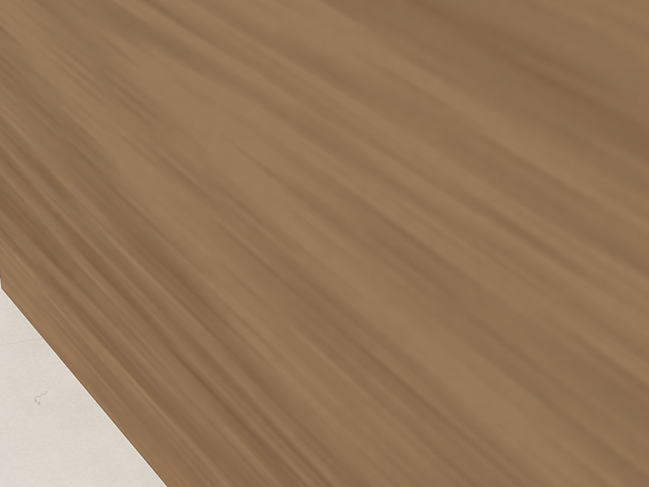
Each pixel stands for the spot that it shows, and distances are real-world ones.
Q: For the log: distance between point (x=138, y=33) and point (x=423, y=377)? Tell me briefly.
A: About 8.2cm.
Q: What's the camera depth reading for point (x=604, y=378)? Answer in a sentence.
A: I'd estimate 14.4cm.
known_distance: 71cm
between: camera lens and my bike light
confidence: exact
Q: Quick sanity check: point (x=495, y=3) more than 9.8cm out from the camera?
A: yes
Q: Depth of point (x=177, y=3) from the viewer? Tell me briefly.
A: Maybe 20.5cm.
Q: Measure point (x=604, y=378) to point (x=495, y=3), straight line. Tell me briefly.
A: 4.2cm or so.
